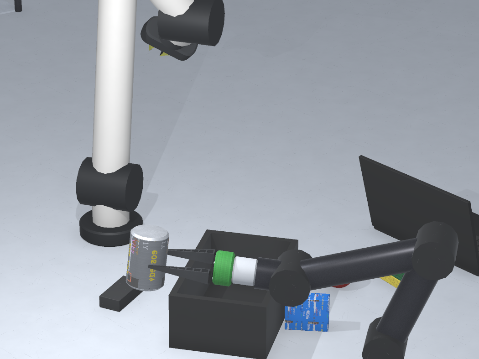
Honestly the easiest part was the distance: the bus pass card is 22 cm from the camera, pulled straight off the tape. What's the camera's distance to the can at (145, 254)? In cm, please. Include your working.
True size ≈ 7.3 cm
Endpoints: (128, 255), (166, 259)
Size in the image = √((166 − 128)² + (259 − 255)²) = 38 px
Focal length ≈ 1800 px
Distance from the camera = focal length × true size / size in the image = 1800 × 7.3 / 38 = 345.8 cm
